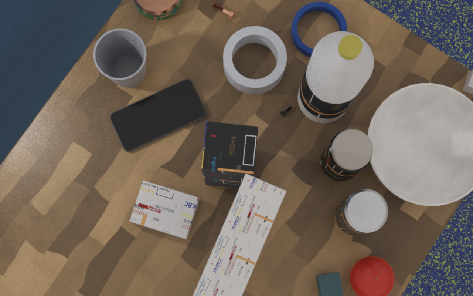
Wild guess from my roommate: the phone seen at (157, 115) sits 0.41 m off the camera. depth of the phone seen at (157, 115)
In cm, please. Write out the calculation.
Actual size ≈ 7.4 cm
Edges: (149, 95), (167, 135)
Size in the image = sqrt((167 - 149)^2 + (135 - 95)^2) = 44 px
Focal length ≈ 790 px
Depth = focal length * actual size / size in the image = 790 * 7.4 / 44 = 132.9 cm
